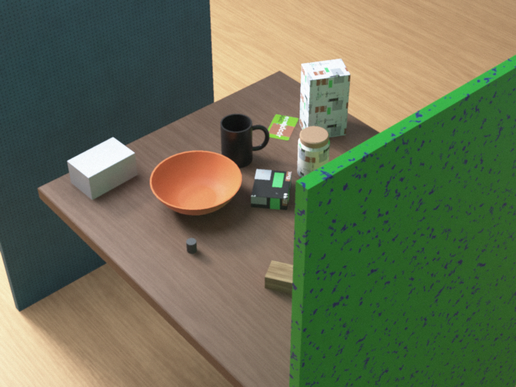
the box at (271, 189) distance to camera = 1.73 meters.
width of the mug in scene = 0.1 meters.
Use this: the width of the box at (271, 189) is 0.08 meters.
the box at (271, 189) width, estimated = 0.08 meters.
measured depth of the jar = 1.89 meters.
